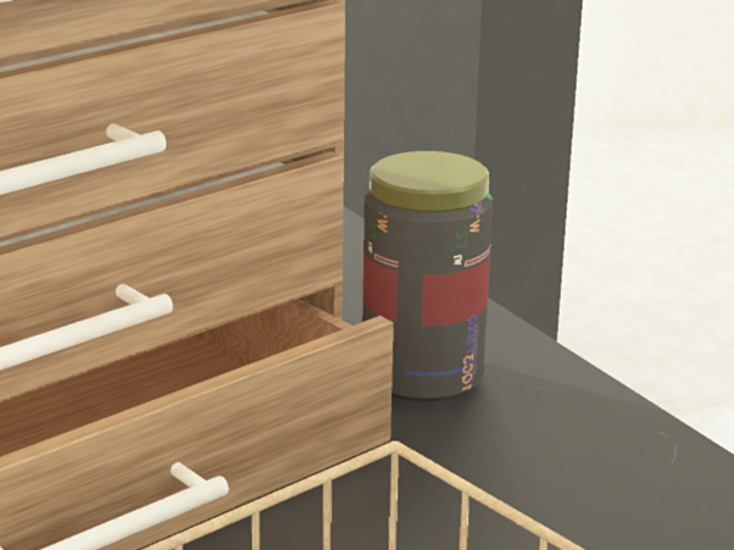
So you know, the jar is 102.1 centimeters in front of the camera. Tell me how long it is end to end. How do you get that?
Depth = 102.1 cm (given)
Opposite edges: (425, 400), (429, 152)
Size in the image = √((429 − 425)² + (400 − 152)²) = 248 px
Focal length ≈ 1530 px
Physical size = depth × size in the image / focal length = 102.1 × 248 / 1530 = 16.5 cm
